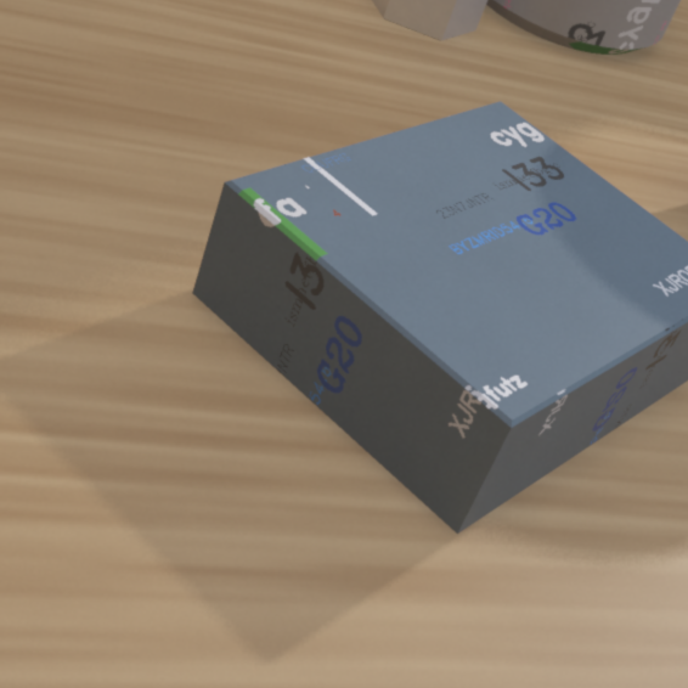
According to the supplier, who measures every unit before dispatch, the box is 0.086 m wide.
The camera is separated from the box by 0.263 m.
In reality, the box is 0.086 m wide.
